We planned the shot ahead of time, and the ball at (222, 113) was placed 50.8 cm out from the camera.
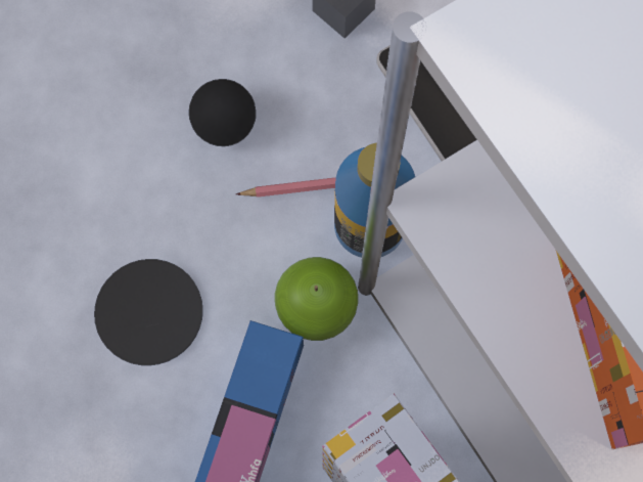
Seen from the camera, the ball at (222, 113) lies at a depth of 50.8 cm.
